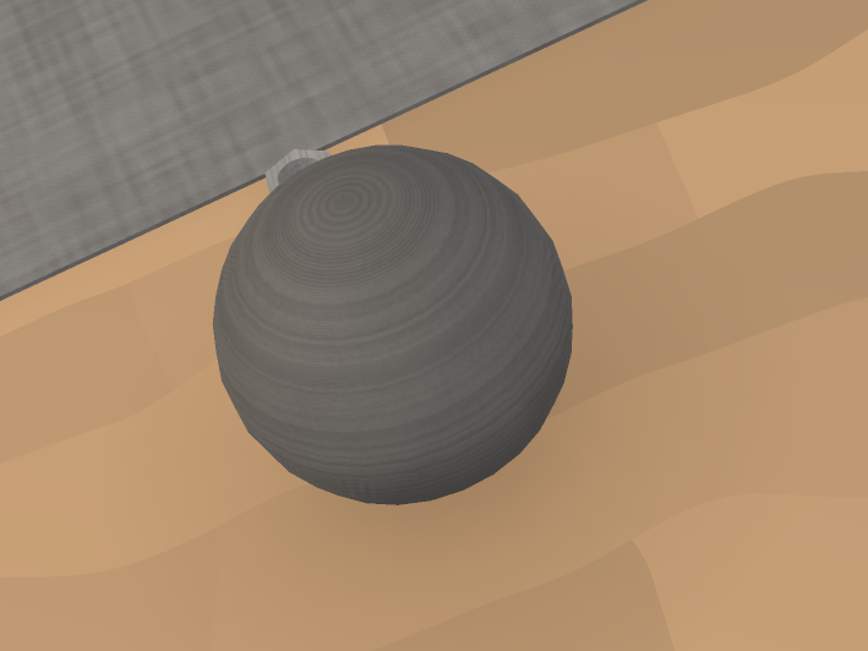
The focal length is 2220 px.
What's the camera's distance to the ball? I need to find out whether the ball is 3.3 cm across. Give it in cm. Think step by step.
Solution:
True size ≈ 5.5 cm
Edges: (234, 403), (554, 243)
Apparent size = √((554 − 234)² + (403 − 243)²) = 358 px
Depth = focal length × true size / apparent size = 2220 × 5.5 / 358 = 34.1 cm
